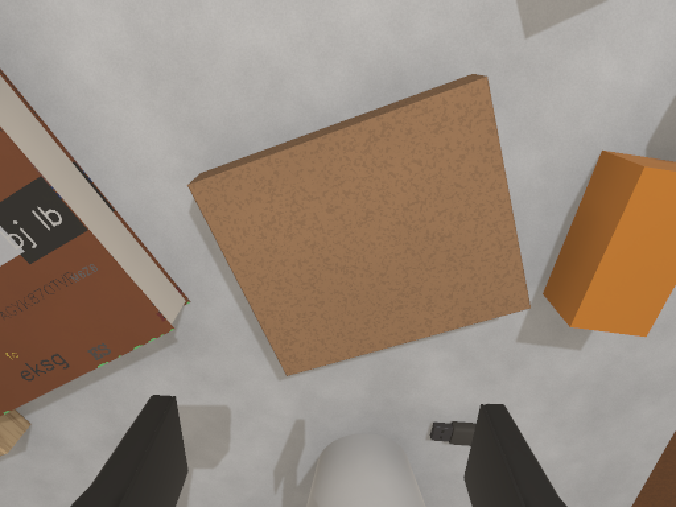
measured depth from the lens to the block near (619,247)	19 cm.
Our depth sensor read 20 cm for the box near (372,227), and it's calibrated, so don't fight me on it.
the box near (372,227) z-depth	20 cm.
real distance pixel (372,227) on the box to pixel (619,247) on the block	11.1 cm.
